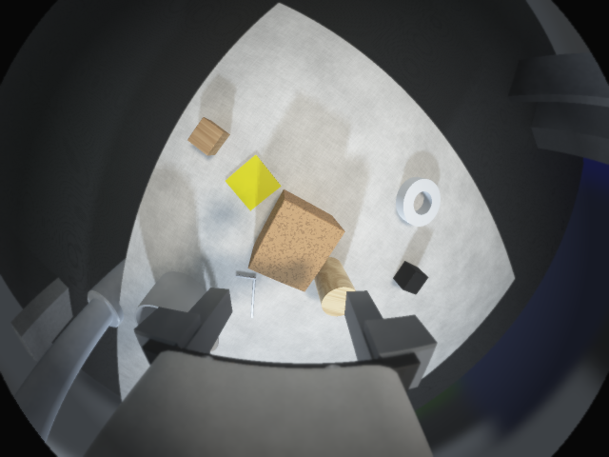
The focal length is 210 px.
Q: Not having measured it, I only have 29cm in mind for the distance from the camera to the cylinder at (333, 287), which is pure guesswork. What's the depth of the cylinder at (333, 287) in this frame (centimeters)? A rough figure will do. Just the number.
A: 21
